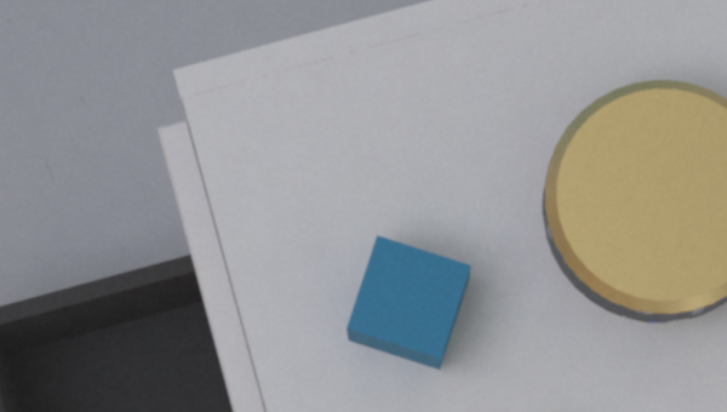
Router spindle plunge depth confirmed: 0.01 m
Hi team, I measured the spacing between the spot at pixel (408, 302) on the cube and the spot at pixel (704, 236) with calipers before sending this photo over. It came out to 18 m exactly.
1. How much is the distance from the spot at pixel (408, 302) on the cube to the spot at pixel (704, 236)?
It looks closer to 0.11 m, so I'd double-check that 18 m.
